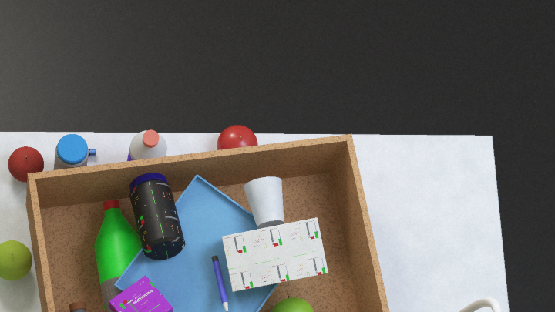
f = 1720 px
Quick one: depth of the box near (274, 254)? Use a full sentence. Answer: The box near (274, 254) is at a depth of 3.05 m.
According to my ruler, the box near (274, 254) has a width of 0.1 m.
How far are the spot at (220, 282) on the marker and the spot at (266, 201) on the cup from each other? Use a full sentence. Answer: A straight line from the spot at (220, 282) on the marker to the spot at (266, 201) on the cup would be 0.17 m long.
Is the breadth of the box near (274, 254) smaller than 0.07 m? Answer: No
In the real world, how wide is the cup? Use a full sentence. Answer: The cup has a width of 0.06 m.
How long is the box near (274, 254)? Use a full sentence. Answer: The overall length of the box near (274, 254) works out to 0.17 m.
